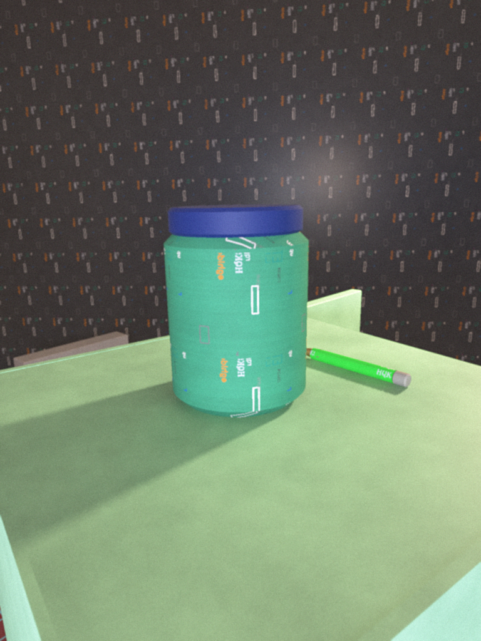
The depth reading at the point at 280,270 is 9 in.
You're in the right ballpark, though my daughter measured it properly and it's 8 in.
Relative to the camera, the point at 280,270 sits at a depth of 8 in.
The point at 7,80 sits 85 in from the camera.
